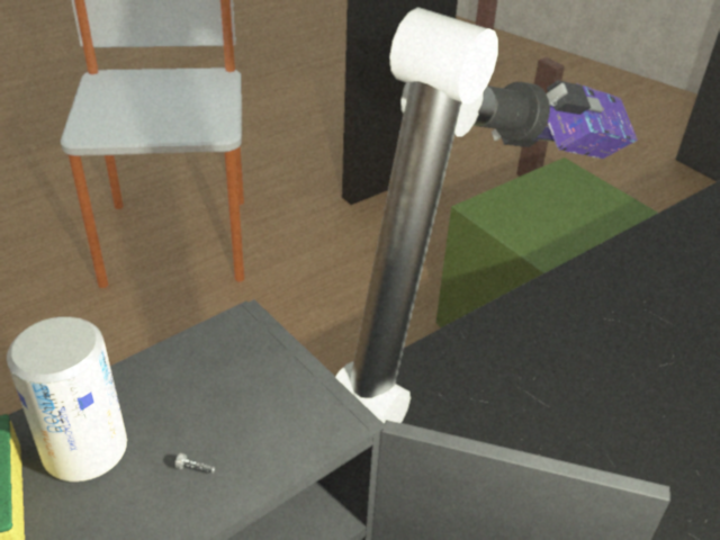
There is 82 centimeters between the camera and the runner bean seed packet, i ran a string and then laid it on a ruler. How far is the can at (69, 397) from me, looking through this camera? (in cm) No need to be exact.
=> Approximately 56 centimeters.
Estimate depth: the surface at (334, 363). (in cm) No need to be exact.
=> Close to 203 centimeters.
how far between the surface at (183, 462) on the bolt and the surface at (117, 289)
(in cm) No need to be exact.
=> About 168 centimeters.
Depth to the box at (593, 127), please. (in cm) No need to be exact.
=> Its depth is about 110 centimeters.
